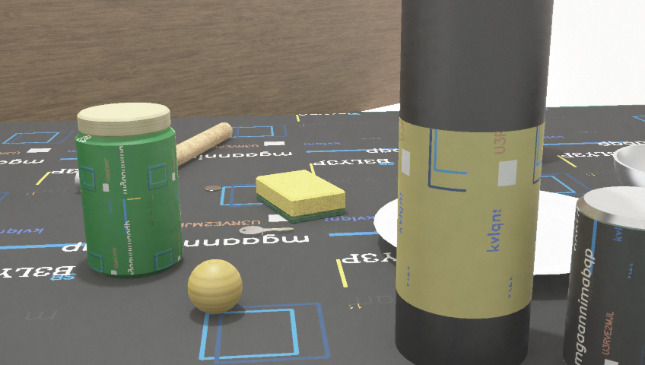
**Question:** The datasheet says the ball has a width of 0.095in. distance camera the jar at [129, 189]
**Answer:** Approx. 23.3in.

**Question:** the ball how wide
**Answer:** It looks closer to 1.5in, so I'd double-check that 0.095in.

